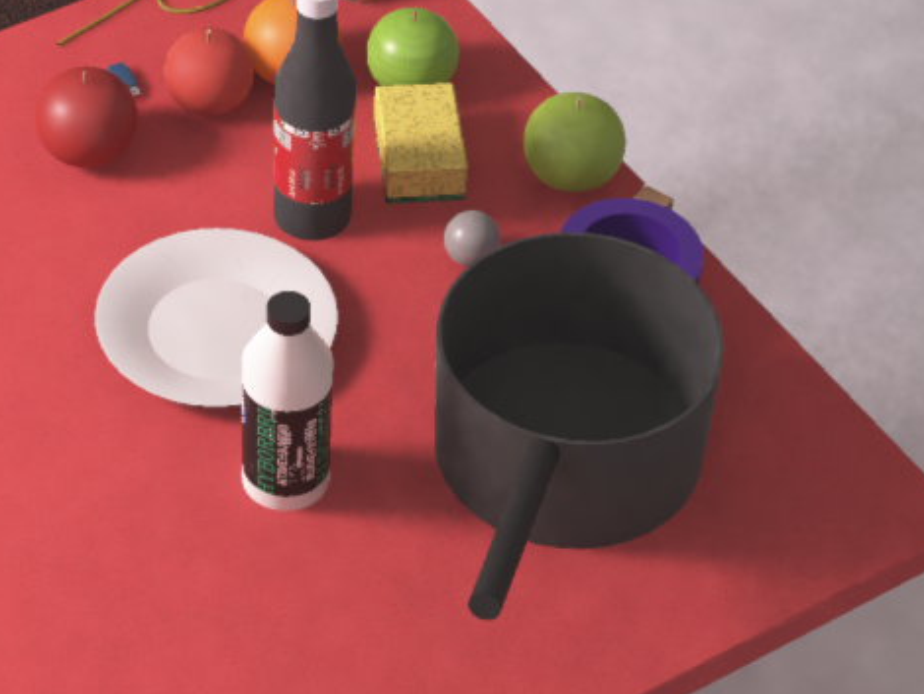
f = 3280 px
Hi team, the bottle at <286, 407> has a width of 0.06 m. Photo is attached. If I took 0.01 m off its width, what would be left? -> 0.05 m
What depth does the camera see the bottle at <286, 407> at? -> 2.21 m
